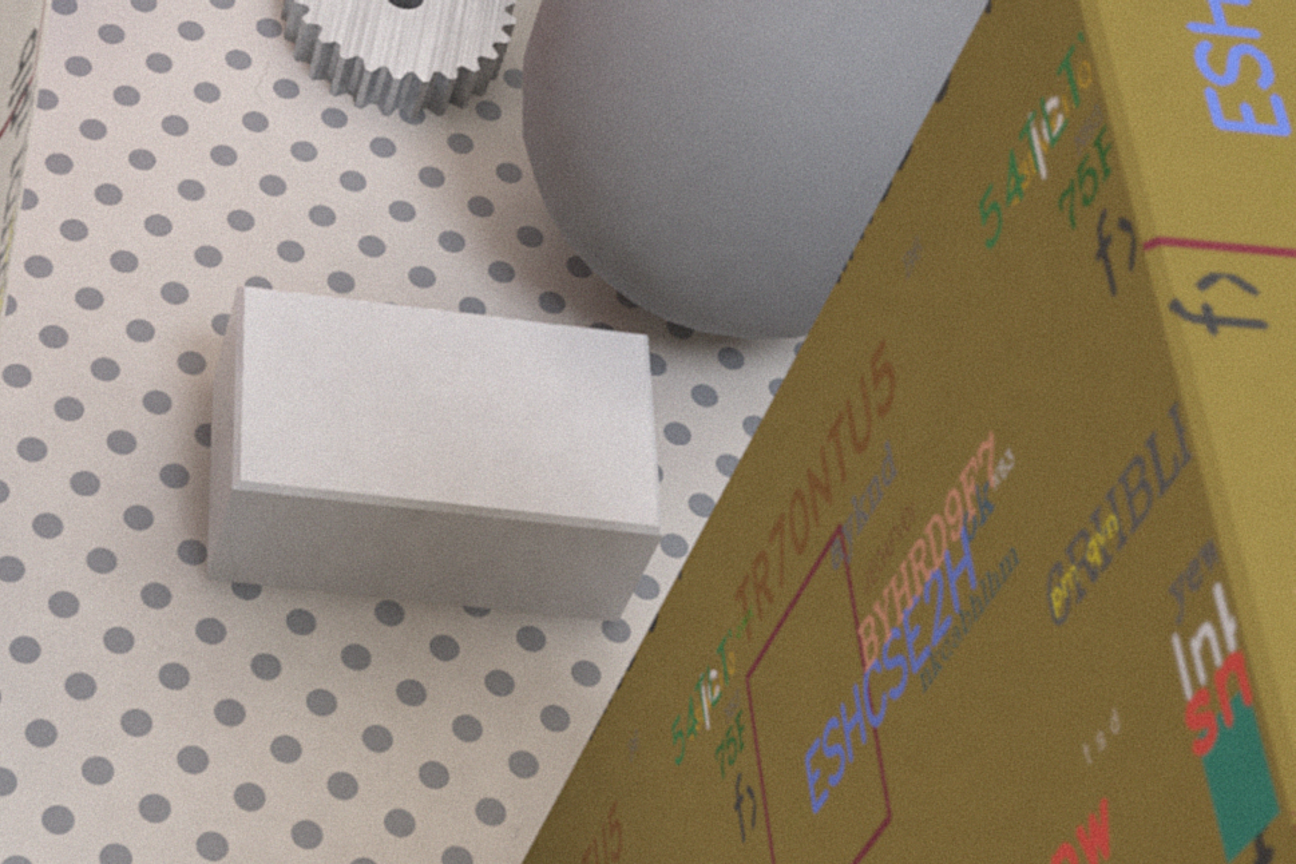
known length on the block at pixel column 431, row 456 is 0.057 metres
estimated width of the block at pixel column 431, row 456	0.038 metres
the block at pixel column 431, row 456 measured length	0.057 metres
